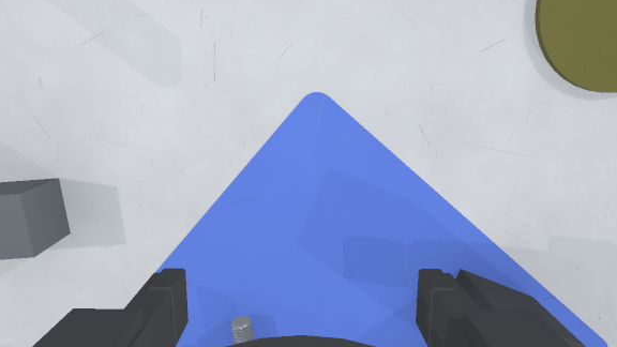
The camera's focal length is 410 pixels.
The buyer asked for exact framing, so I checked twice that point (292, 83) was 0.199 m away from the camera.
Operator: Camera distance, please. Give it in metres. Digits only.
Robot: 0.199
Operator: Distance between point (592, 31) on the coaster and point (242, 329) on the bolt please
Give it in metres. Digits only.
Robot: 0.223
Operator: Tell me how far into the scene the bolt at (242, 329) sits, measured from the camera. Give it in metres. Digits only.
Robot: 0.213
